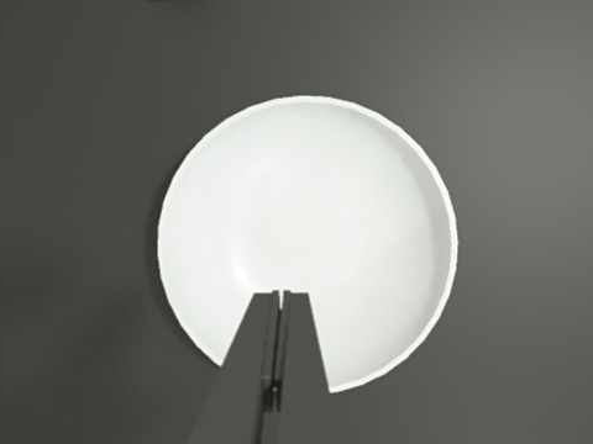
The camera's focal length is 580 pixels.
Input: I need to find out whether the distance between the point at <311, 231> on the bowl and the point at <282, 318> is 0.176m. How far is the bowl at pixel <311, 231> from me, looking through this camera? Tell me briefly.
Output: Depth: 0.356m.
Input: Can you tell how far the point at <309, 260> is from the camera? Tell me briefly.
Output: The point at <309, 260> sits about 0.357m away.
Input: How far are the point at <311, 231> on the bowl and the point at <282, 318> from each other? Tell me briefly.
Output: Just about 0.231m.
